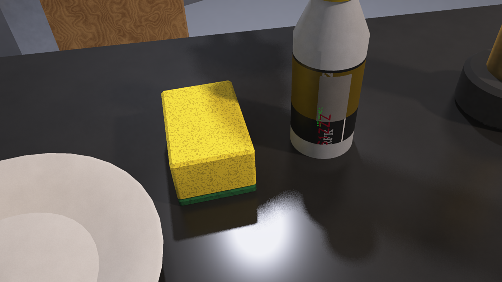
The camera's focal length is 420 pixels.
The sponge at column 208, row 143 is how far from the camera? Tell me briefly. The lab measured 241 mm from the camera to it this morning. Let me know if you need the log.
It's 241 mm, as stated.
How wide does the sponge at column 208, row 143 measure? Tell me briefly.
48 mm wide.
